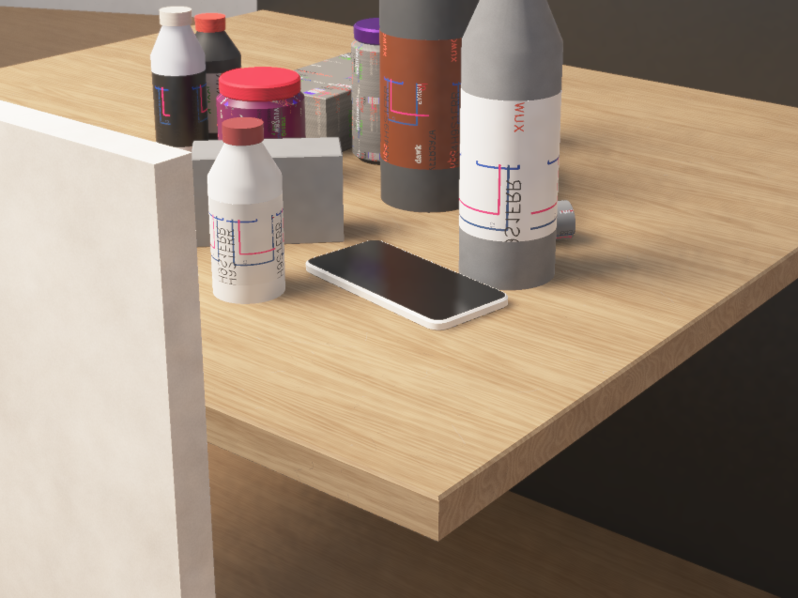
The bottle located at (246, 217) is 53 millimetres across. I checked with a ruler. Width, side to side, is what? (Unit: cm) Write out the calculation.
Real size = 5.3 cm (your figure)
So the width is 5.3 cm.
